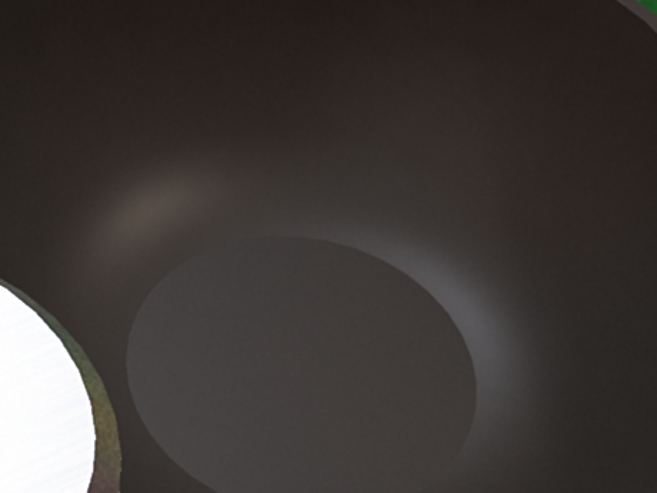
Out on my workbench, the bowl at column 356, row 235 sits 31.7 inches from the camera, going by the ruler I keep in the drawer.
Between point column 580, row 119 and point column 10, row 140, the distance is 5.9 inches.
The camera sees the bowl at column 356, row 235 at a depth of 31.7 inches.
